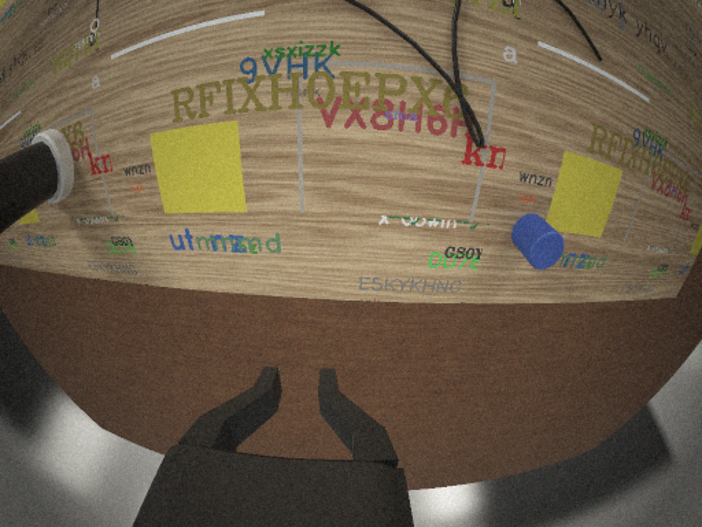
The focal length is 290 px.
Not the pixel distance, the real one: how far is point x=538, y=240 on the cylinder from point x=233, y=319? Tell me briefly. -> About 131.3 centimeters.
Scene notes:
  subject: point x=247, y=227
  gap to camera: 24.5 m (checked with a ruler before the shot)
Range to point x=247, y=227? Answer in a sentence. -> That 24.5 m doesn't fit this picture. I'd estimate 24.5 centimeters.
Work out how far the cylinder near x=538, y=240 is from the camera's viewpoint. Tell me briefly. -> Roughly 19.8 centimeters.
